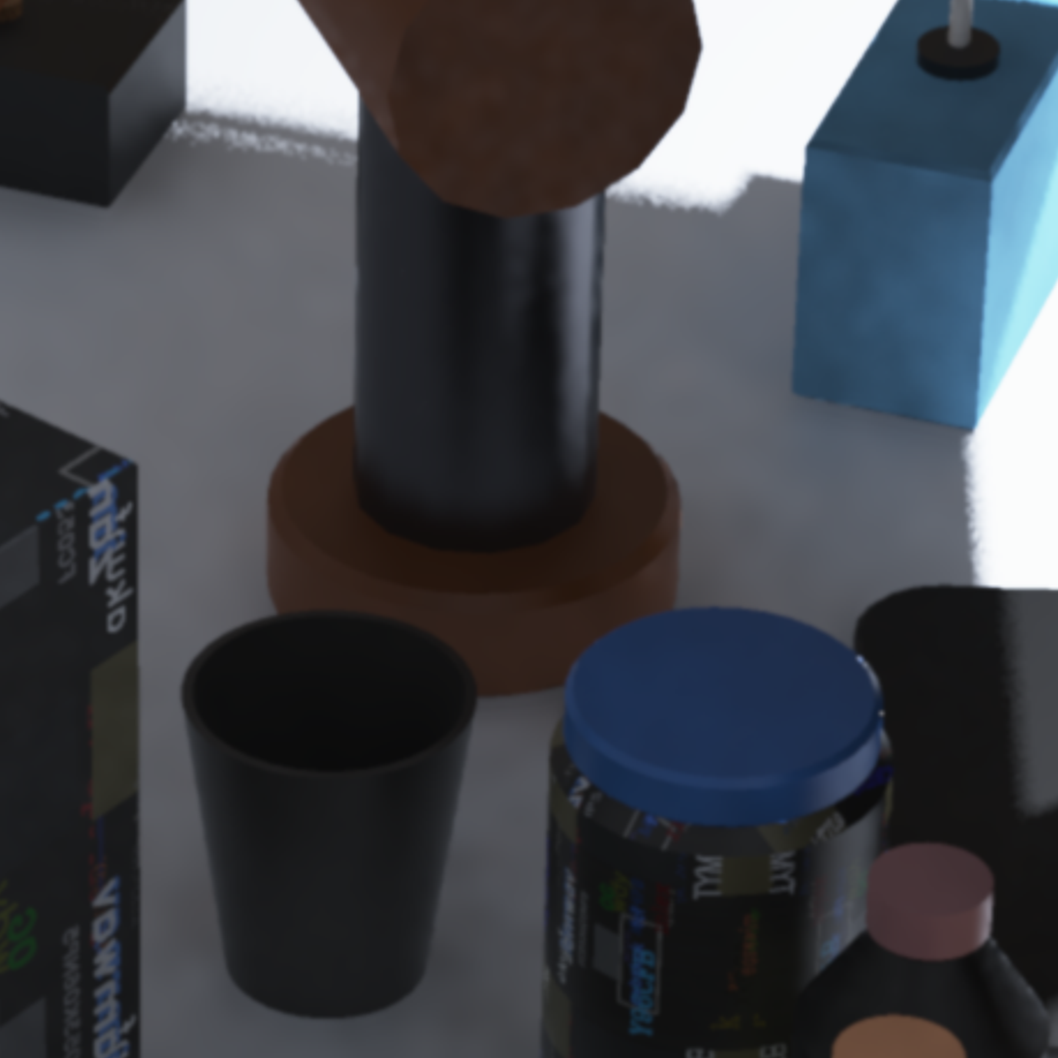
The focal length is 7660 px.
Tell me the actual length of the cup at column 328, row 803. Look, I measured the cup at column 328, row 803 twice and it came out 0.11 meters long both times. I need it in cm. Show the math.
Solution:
True size = 11.0 cm (as stated)
No estimate is needed, so the answer is 11.0 cm.
